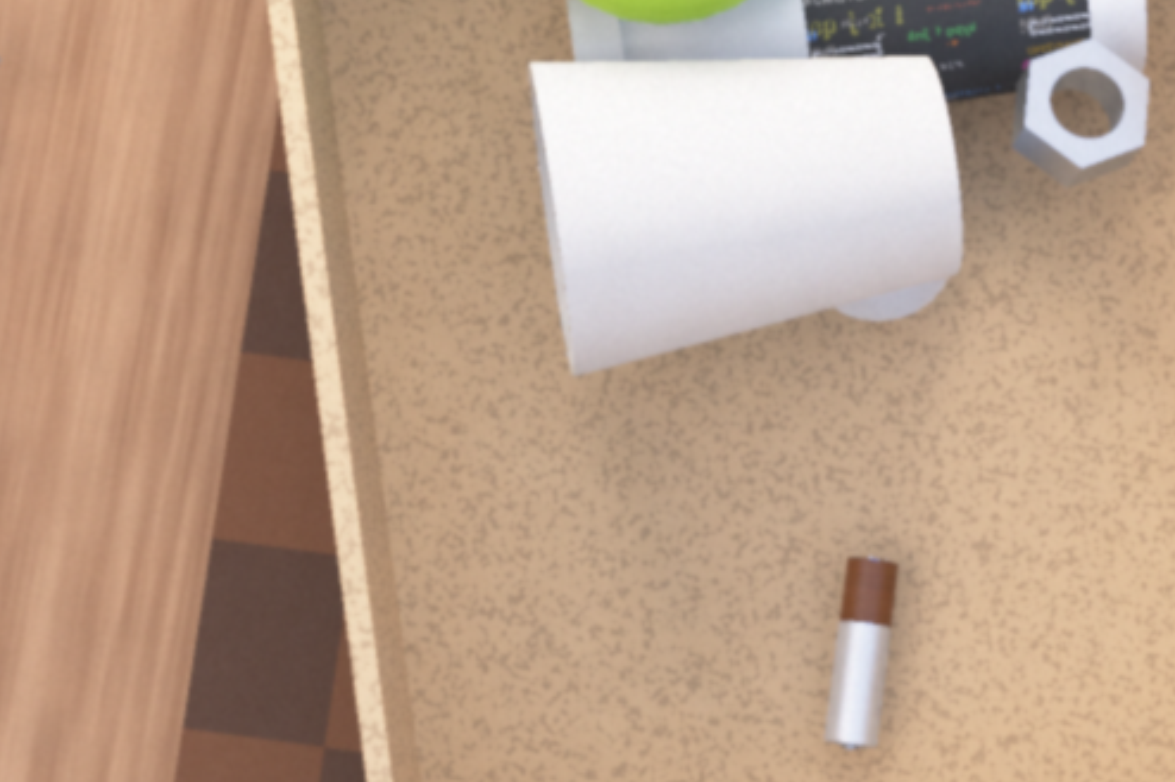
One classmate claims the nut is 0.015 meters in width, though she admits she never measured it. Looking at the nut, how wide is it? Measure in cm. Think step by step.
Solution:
Distance ≈ 95.9 cm
Endpoints: (1024, 71), (1136, 155)
Span in pixels = √((1136 − 1024)² + (155 − 71)²) = 140 px
Focal length ≈ 3640 px
Real span = distance × span in pixels ÷ focal length = 95.9 × 140 ÷ 3640 = 3.7 cm
